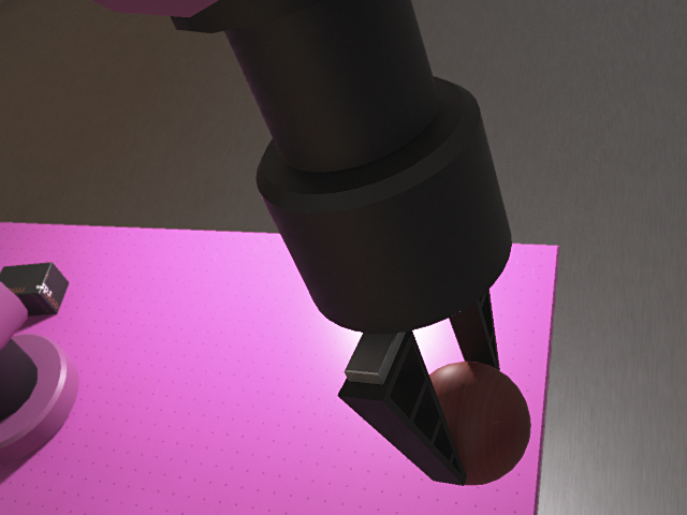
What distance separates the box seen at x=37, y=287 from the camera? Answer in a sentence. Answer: The camera is 85.5 cm from the box seen at x=37, y=287.
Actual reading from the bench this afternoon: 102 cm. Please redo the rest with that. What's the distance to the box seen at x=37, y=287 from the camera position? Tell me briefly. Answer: Based on your figure, 102 cm.
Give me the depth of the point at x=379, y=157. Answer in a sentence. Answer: It's 27.2 cm away.
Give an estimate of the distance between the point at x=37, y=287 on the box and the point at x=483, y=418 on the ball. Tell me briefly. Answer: 80.7 cm
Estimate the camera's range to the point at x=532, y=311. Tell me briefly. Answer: 88 cm from the camera.
